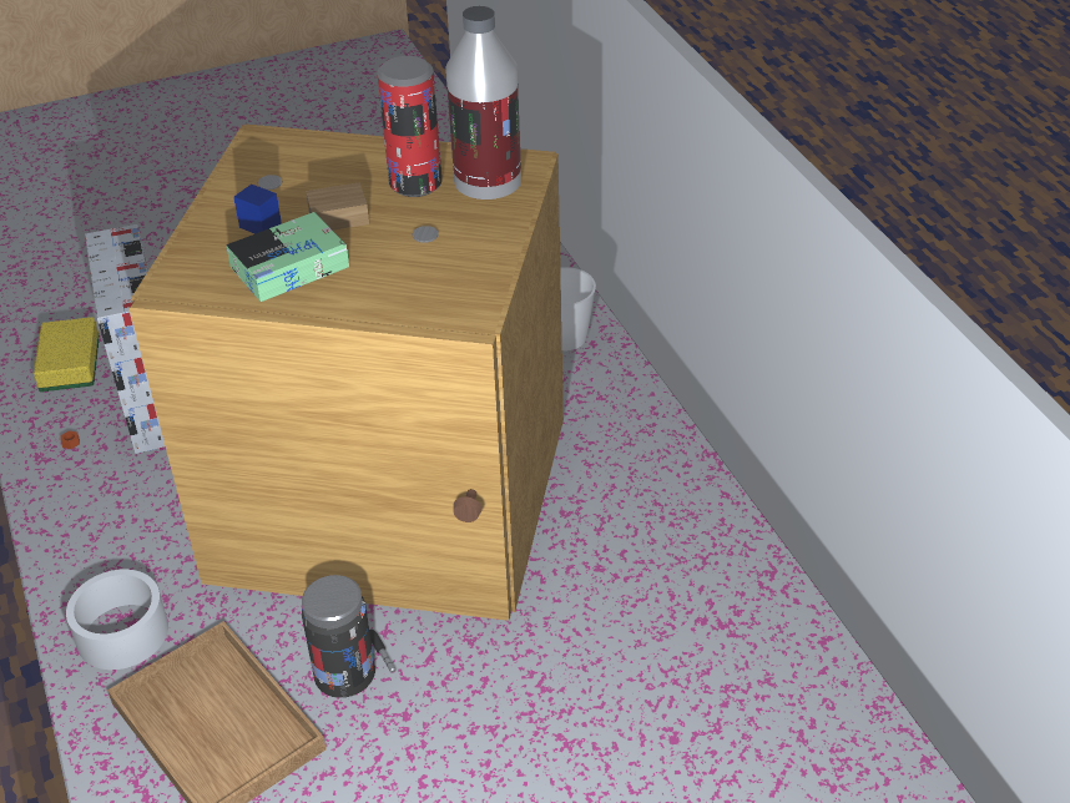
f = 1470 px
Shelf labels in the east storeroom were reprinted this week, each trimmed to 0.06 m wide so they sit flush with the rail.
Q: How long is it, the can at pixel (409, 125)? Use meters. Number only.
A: 0.14
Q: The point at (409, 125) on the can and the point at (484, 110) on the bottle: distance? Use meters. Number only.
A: 0.07
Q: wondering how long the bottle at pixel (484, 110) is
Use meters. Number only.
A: 0.19
